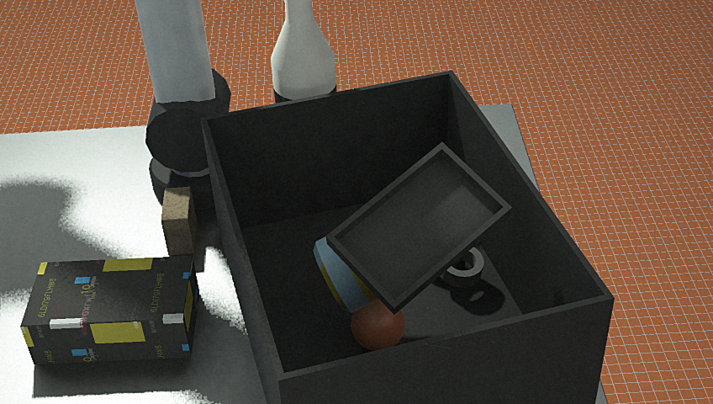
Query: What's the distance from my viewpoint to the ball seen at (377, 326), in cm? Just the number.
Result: 98.9
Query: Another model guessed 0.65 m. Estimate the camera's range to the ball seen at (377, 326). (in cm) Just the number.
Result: 98.9
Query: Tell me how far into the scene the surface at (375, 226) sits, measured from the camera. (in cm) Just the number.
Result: 95.4
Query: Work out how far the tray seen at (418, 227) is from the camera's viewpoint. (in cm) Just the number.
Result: 95.2
